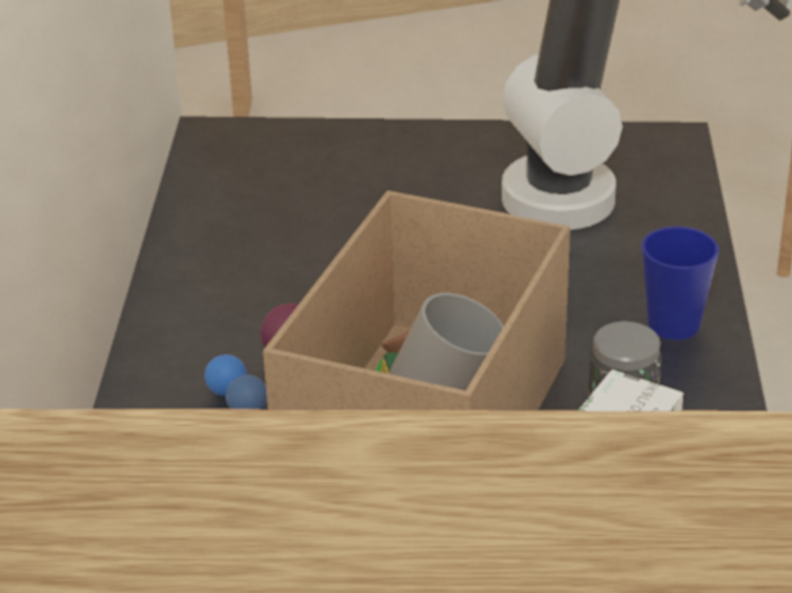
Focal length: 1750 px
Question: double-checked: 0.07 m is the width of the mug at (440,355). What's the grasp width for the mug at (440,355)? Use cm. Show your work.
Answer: Actual size = 7.0 cm (your figure)
There's nothing to calculate: the width is 7.0 cm.
